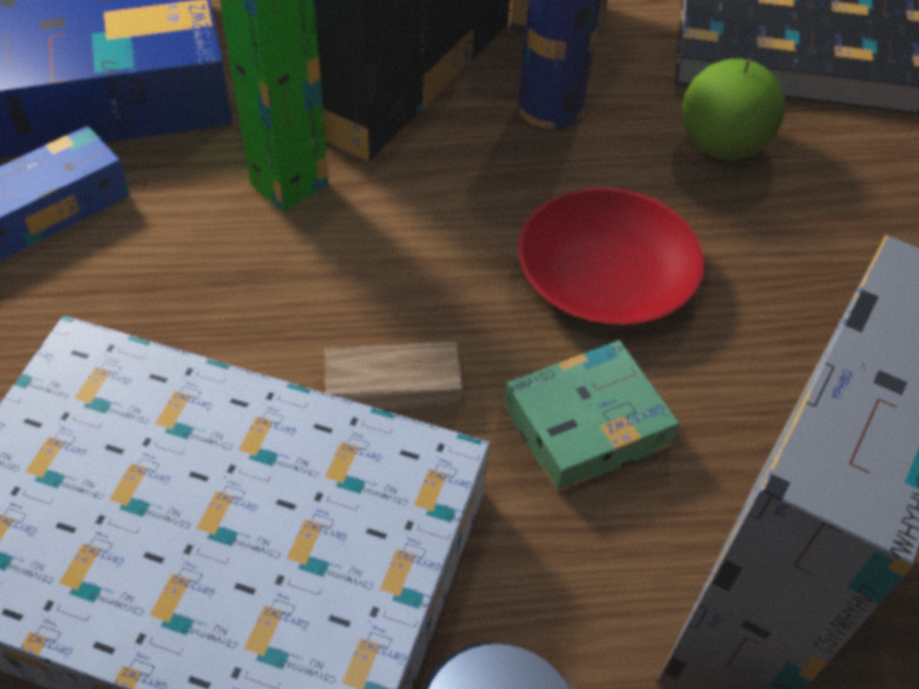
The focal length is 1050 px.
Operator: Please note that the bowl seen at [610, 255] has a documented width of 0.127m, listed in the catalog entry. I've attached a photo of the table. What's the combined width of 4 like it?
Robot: 0.508m
